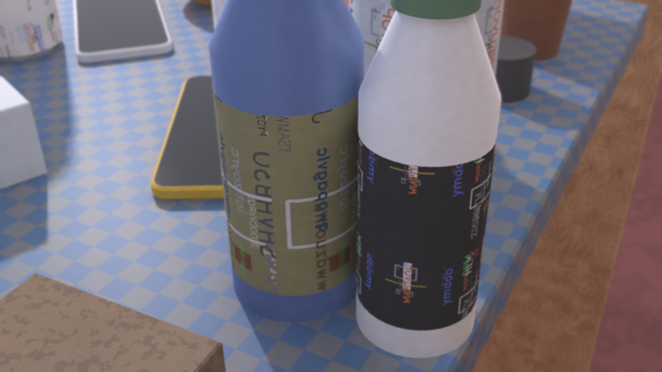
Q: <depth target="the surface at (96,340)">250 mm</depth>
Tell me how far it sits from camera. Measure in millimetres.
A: 250 mm.
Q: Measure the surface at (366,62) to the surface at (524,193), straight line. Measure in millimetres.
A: Roughly 114 mm.
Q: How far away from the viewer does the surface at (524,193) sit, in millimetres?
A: Roughly 407 mm.
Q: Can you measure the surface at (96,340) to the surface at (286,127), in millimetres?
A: Roughly 98 mm.
